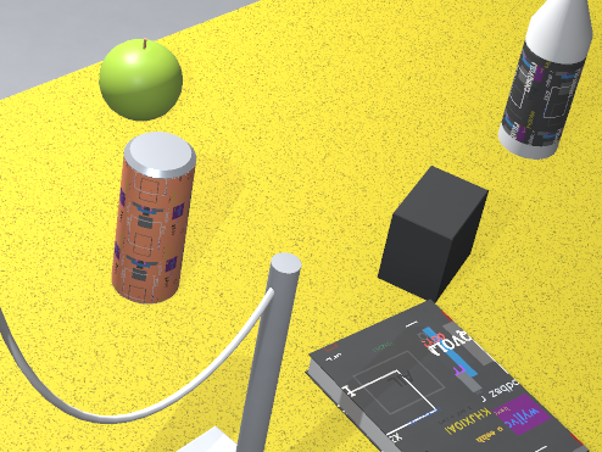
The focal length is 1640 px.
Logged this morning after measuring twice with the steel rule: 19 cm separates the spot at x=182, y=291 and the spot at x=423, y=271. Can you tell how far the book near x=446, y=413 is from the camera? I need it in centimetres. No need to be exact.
119
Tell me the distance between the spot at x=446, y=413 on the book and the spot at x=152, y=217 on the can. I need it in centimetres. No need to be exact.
26
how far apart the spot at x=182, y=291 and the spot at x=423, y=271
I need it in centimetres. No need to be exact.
19
